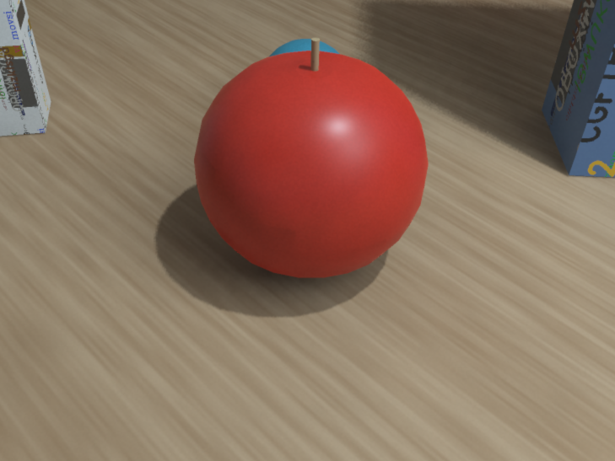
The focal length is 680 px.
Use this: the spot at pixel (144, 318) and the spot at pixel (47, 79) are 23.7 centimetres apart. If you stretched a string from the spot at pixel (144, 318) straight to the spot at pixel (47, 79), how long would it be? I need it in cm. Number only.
23.7
